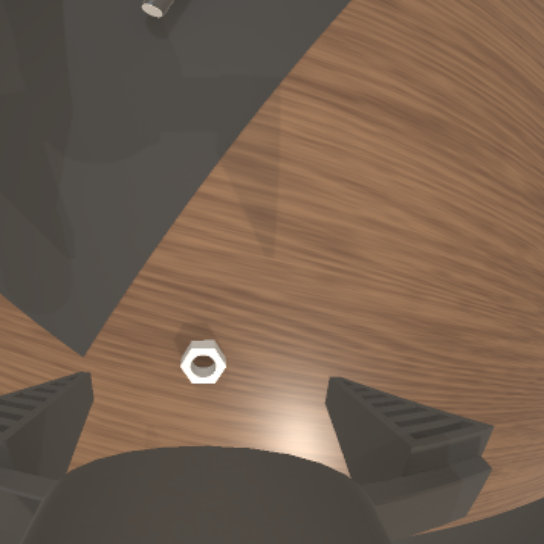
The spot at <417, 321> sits 156 mm from the camera.
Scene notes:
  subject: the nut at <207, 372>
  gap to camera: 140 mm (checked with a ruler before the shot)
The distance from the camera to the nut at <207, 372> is 140 mm.
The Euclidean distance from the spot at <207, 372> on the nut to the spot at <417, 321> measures 103 mm.
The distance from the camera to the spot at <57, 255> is 121 mm.
